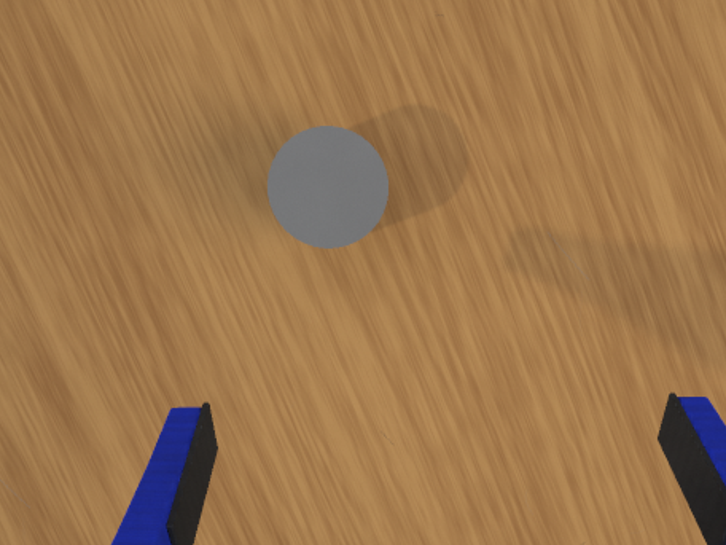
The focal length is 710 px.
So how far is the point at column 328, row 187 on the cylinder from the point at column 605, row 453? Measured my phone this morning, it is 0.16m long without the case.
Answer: About 0.122m, straight-line.
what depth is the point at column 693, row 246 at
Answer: About 0.213m.
